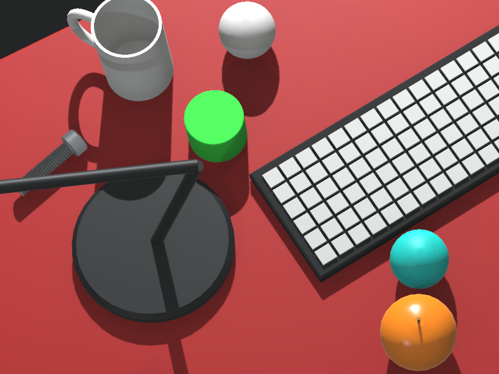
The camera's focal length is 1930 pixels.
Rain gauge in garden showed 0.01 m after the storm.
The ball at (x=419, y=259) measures 0.06 m across.
